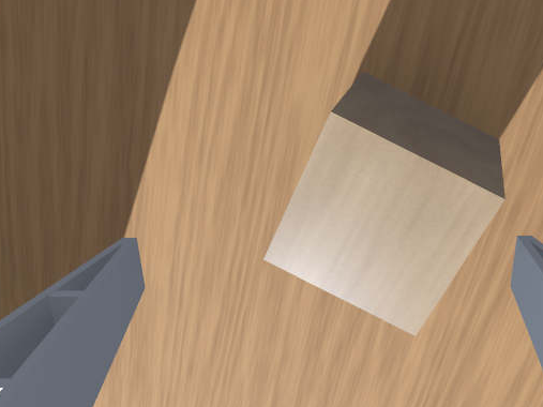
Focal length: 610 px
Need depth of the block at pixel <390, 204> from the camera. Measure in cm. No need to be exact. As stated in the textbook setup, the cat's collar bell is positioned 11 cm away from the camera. Looks like 13 cm.
